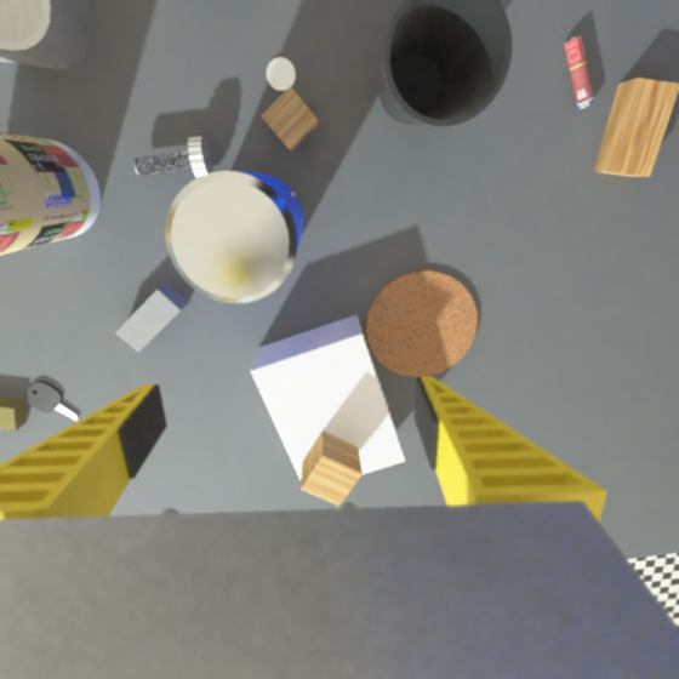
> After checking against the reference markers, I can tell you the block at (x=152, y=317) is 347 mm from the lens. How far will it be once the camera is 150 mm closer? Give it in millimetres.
197
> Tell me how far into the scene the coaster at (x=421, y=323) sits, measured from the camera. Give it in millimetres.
380
